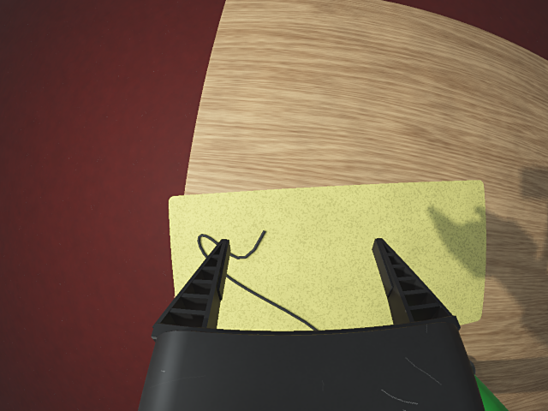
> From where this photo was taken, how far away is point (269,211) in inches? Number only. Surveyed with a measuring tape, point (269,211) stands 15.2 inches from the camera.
15.2
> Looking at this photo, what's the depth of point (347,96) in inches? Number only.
15
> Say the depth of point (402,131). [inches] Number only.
14.6
